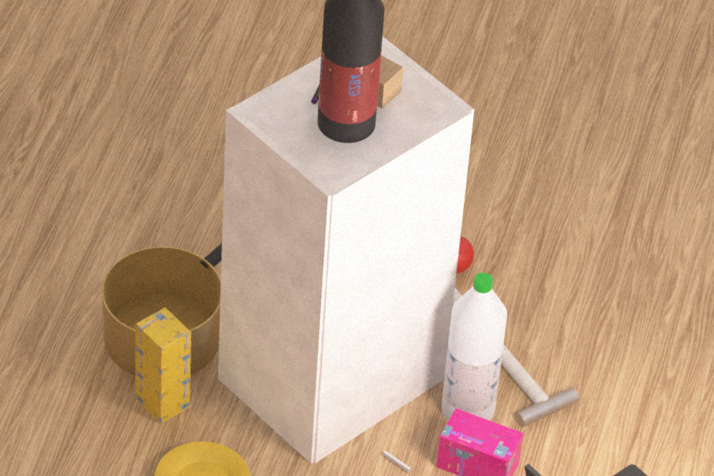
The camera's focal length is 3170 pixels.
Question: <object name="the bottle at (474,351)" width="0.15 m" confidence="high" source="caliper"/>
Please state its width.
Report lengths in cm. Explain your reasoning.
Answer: Real size = 15.0 cm (from the question)
No estimate is needed, so the answer is 15.0 cm.
